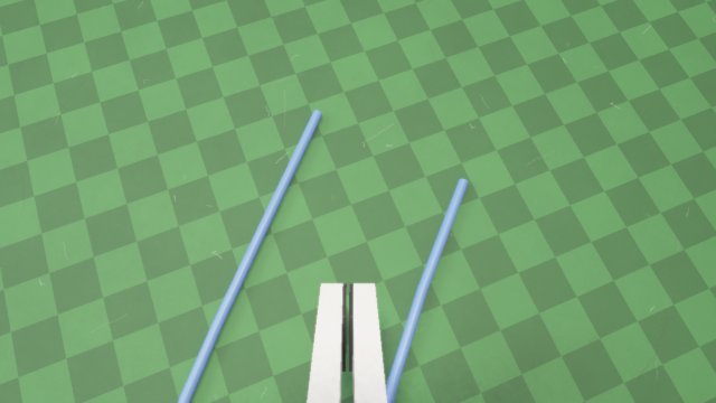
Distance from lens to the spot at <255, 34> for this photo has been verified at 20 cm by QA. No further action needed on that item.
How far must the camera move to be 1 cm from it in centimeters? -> 19
